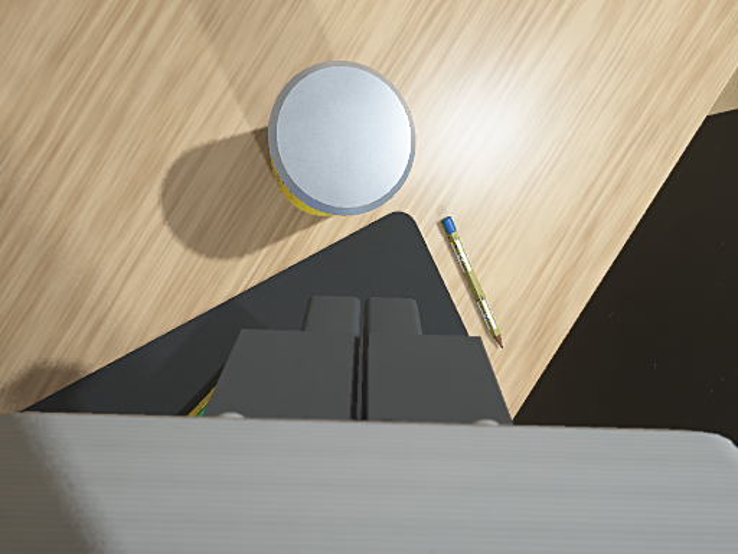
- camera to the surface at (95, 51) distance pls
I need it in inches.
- Around 10.4 in.
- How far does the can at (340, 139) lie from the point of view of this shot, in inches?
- Its depth is about 7.8 in.
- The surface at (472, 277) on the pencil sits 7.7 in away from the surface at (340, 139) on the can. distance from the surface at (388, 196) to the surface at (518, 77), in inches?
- Straight line: 8.5 in.
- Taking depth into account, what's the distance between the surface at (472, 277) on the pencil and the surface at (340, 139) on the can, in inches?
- It's 7.7 in, as stated.
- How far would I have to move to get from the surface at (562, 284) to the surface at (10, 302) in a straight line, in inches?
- 18 in
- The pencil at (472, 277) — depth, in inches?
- It's 14.2 in away.
